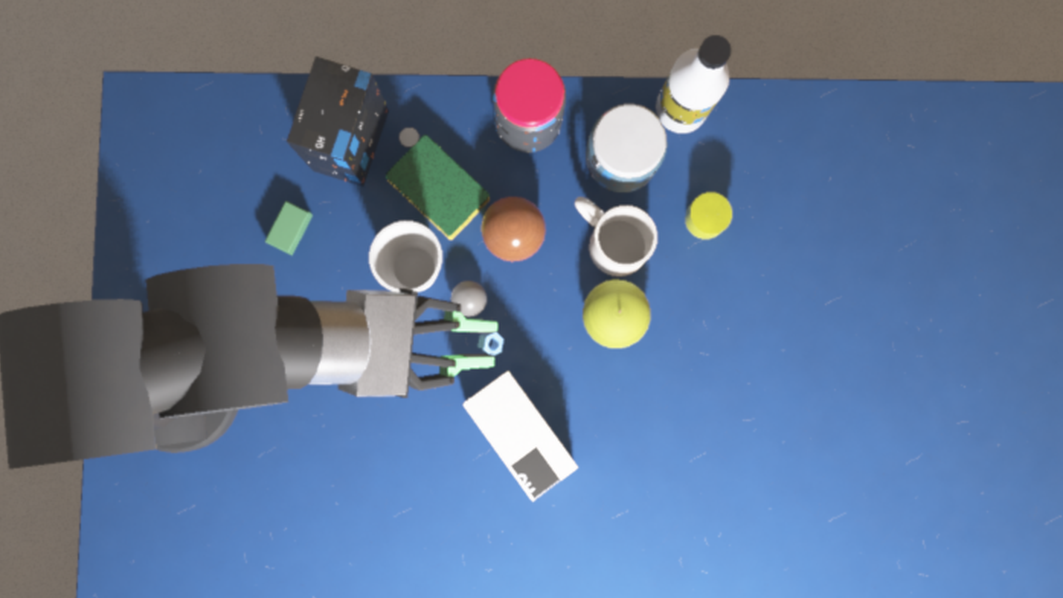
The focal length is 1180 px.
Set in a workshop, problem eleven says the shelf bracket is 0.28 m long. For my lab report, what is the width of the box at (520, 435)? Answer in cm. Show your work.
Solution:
Distance from the camera ~ 124.3 cm
Endpoints: (497, 452), (541, 420)
Apparent size = sqrt((541 - 497)**2 + (452 - 420)**2) = 54 px
Actual size = distance from the camera * apparent size / focal length = 124.3 * 54 / 1180 = 5.7 cm
